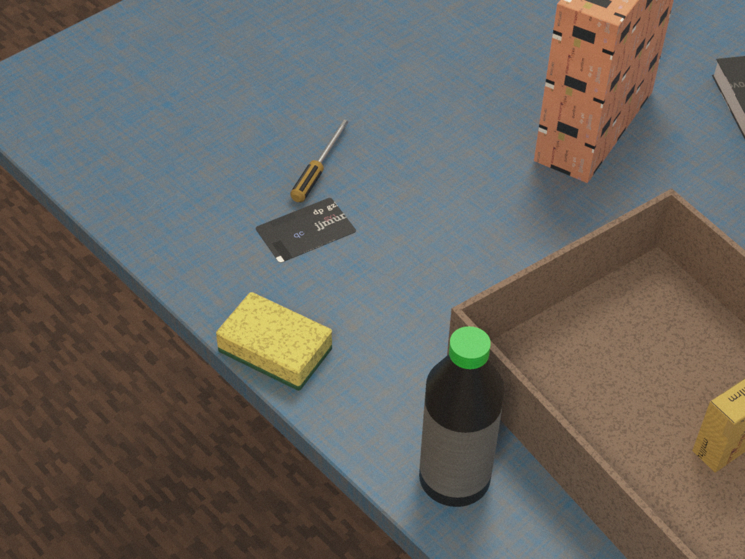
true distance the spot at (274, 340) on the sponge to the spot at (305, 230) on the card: 16.4 cm
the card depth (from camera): 127.9 cm
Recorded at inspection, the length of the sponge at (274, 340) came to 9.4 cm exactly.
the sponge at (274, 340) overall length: 9.4 cm
